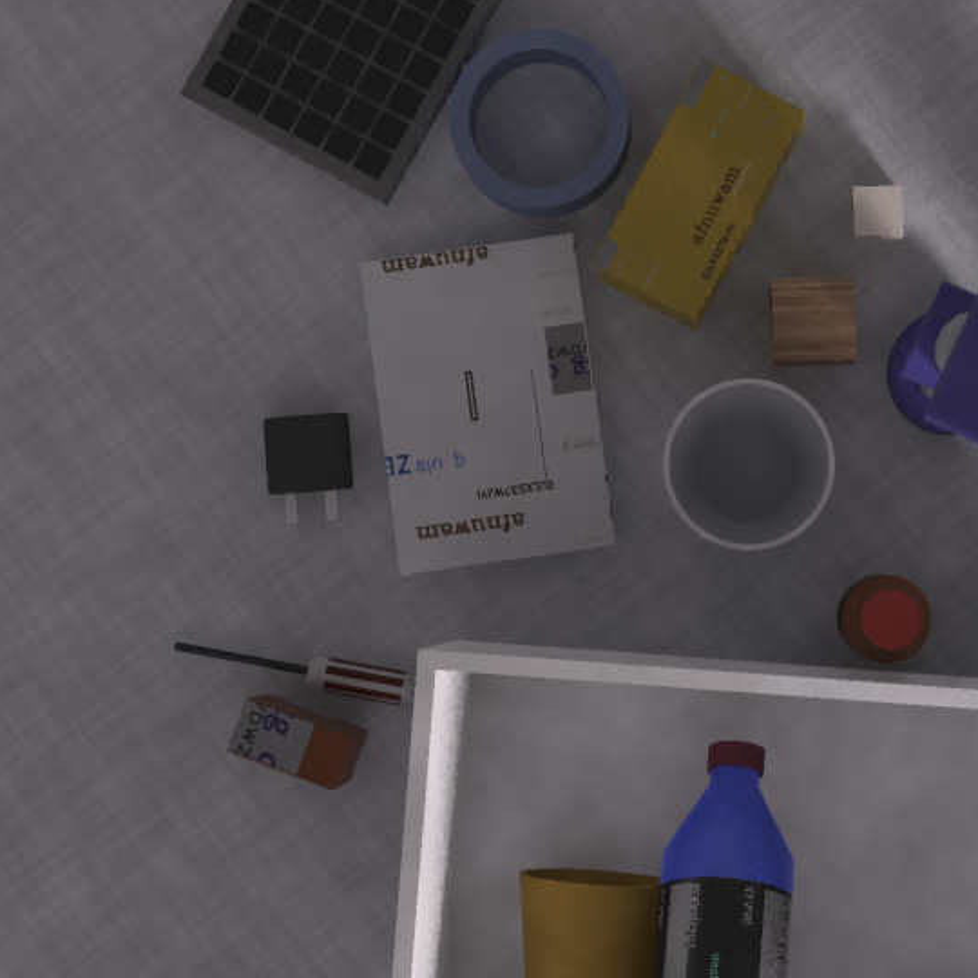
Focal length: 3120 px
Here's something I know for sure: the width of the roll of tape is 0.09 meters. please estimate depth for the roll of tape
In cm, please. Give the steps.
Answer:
True size ≈ 9.0 cm (as stated)
Edges: (463, 162), (620, 83)
Apparent size = √((620 − 463)² + (162 − 83)²) = 176 px
Depth = focal length × true size / apparent size = 3120 × 9.0 / 176 = 159.5 cm
